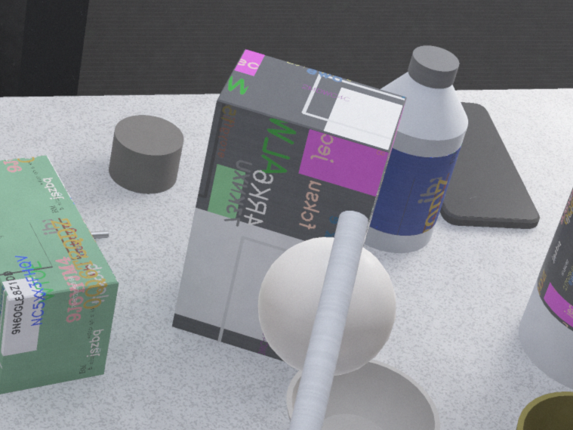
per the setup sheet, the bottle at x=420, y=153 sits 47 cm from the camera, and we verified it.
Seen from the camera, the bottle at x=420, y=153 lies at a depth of 47 cm.
